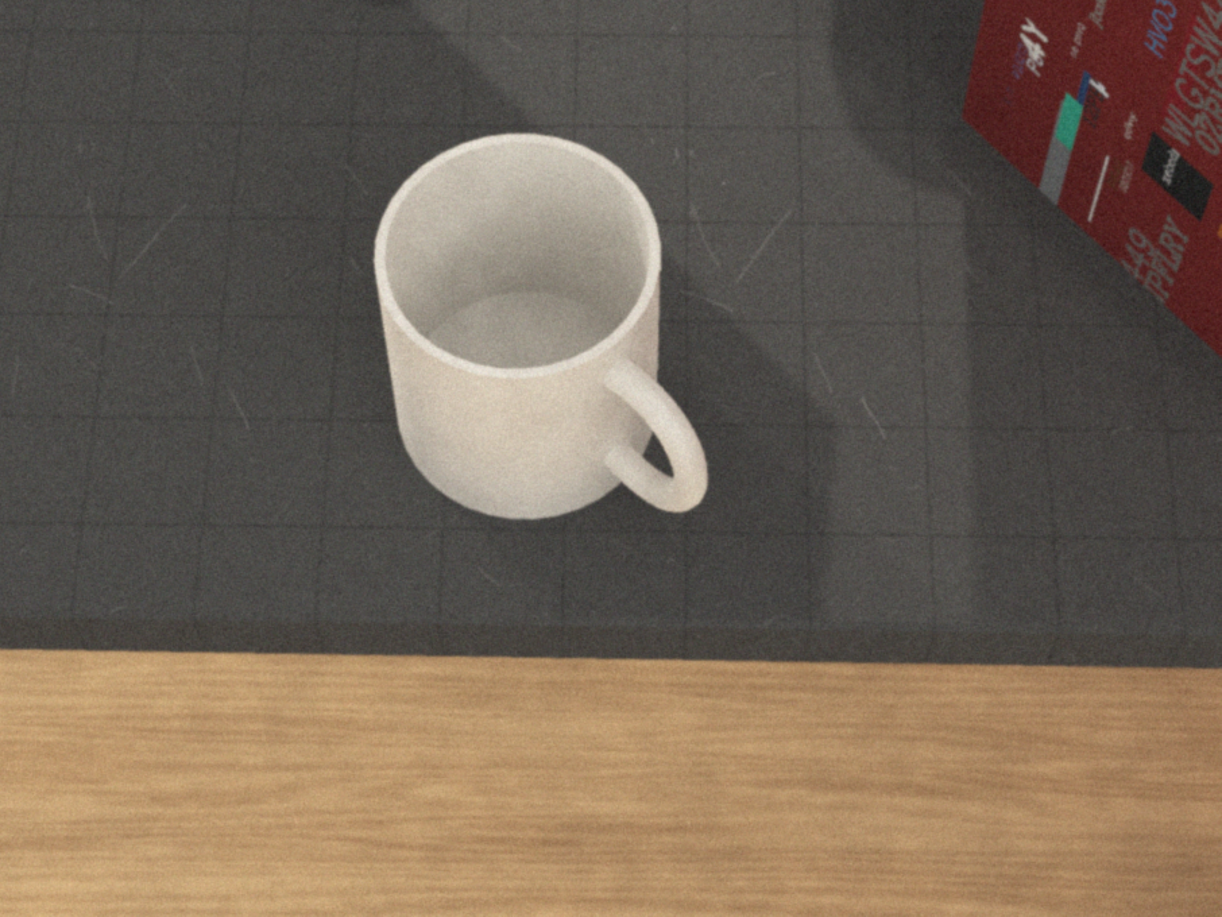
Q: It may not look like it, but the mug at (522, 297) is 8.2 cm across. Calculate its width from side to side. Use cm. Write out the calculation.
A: Real size = 8.2 cm (from the question)
No estimate is needed, so the answer is 8.2 cm.
